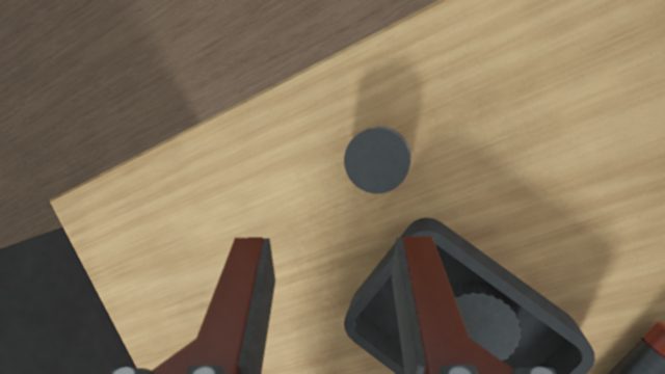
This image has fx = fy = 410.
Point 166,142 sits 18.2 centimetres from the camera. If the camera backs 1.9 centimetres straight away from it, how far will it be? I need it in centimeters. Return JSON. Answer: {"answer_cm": 20.1}
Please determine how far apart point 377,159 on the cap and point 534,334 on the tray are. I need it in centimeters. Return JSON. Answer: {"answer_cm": 9.3}
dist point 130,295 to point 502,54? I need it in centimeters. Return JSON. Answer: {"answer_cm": 19.9}
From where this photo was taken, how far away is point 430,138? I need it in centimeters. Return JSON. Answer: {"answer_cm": 15.6}
